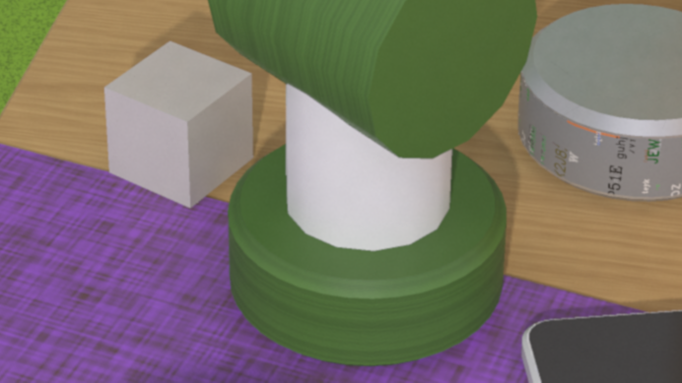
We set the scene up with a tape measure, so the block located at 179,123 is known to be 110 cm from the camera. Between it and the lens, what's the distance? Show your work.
Depth ≈ 110.0 cm (given)
Answer: 110.0 cm
